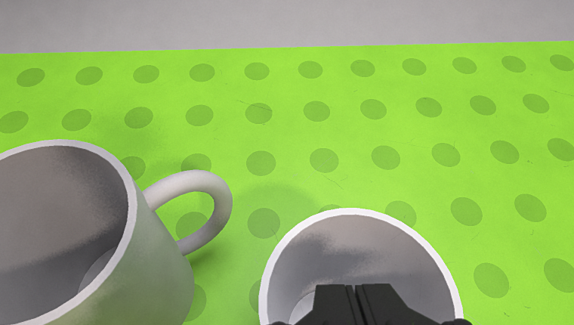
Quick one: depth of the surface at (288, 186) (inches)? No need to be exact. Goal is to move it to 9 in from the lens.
It's 10 in away.
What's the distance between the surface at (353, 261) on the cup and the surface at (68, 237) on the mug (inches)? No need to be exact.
About 6 in apart.
